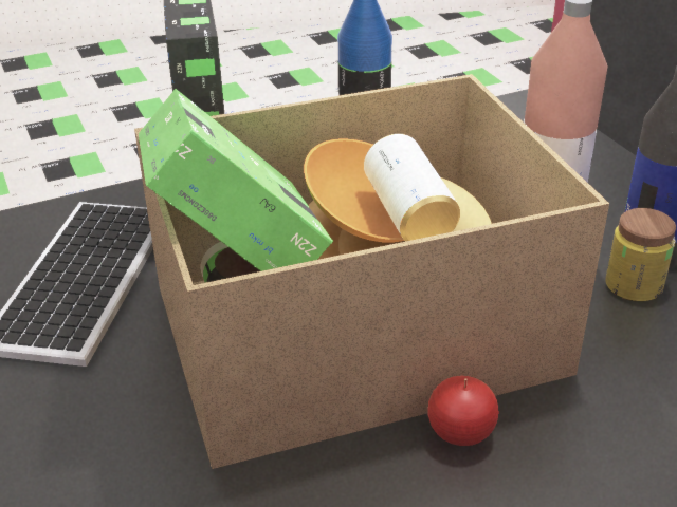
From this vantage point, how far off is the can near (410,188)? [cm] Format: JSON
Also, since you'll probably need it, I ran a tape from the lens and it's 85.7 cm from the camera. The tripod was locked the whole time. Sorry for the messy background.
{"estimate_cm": 85.7}
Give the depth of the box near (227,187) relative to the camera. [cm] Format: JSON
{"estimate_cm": 74.3}
